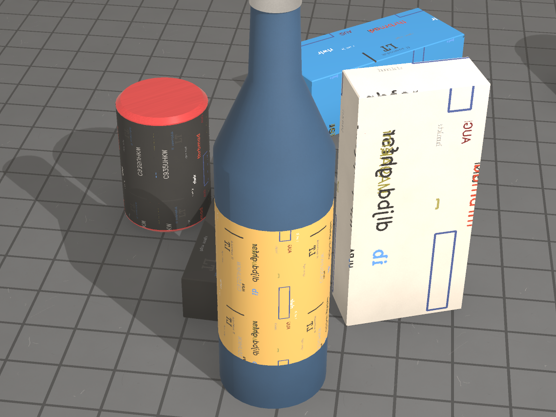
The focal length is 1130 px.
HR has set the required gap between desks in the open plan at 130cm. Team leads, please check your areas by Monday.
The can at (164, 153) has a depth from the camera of 89.2cm.
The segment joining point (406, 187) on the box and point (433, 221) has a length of 4cm.
